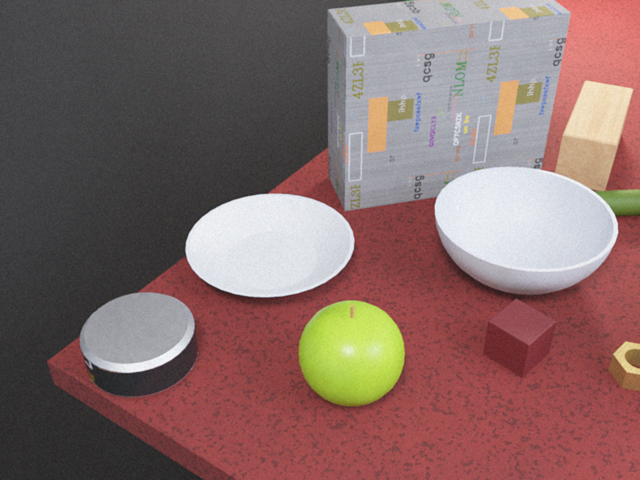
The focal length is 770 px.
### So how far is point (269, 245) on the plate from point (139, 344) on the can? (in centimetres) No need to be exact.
roughly 18 centimetres

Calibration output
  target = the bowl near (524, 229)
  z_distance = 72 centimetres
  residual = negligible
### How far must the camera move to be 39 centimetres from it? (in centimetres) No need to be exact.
33 centimetres

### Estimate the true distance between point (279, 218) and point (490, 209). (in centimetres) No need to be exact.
roughly 20 centimetres

